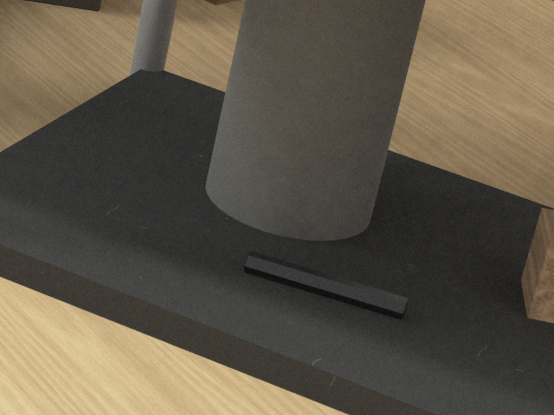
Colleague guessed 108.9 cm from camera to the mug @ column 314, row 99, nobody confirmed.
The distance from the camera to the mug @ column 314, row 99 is 85.1 cm.
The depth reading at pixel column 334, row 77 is 84.7 cm.
